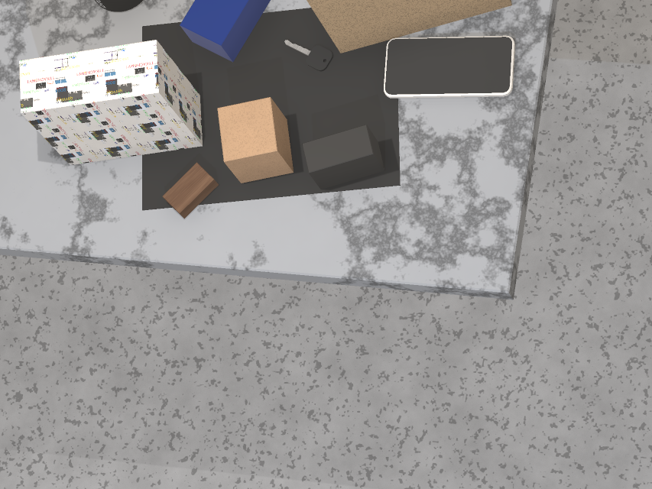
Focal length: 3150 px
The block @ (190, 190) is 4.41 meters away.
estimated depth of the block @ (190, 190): 4.41 meters
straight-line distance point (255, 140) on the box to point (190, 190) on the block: 0.14 meters
